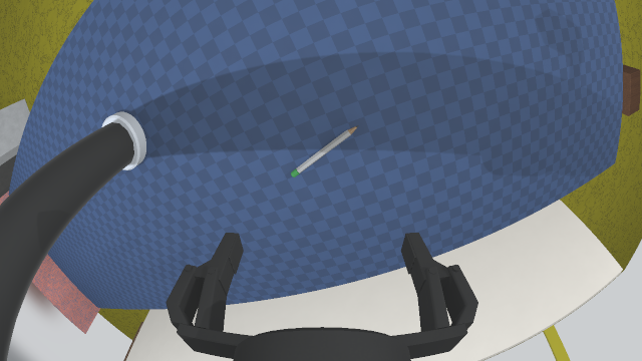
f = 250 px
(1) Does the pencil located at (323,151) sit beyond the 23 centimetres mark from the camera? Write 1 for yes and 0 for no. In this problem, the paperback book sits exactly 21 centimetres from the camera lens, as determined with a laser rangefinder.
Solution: 1.
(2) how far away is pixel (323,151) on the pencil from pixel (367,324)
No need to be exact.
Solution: Around 52 centimetres.
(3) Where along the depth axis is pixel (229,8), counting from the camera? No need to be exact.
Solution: Around 22 centimetres.
